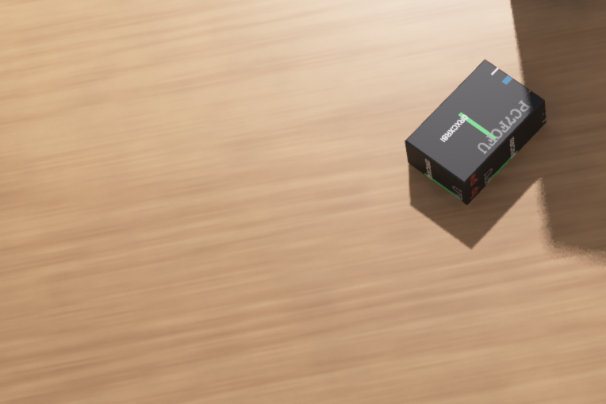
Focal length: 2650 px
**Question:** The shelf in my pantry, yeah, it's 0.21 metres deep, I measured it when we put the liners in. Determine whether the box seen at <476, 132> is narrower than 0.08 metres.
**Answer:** yes

